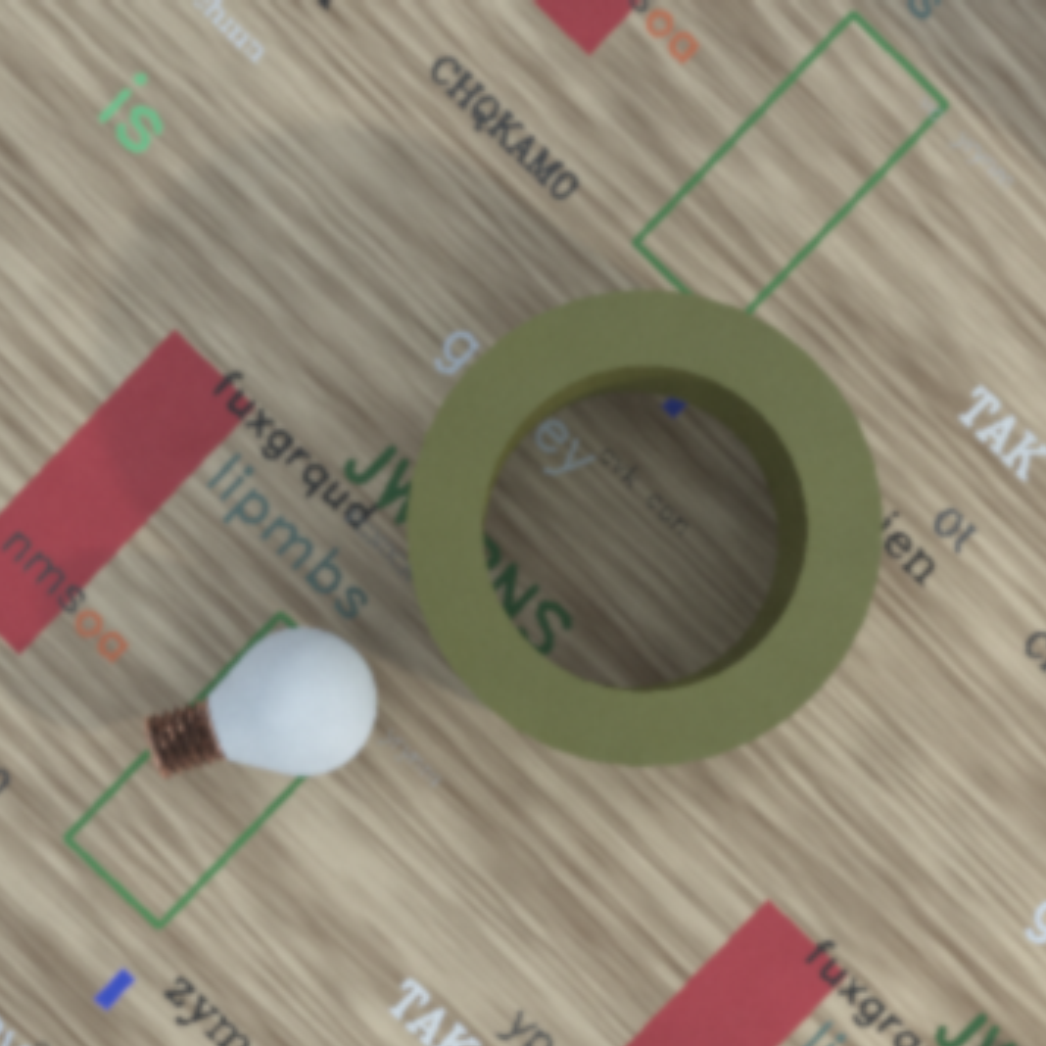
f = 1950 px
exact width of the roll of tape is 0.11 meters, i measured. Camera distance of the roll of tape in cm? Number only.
45.5
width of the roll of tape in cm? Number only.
11
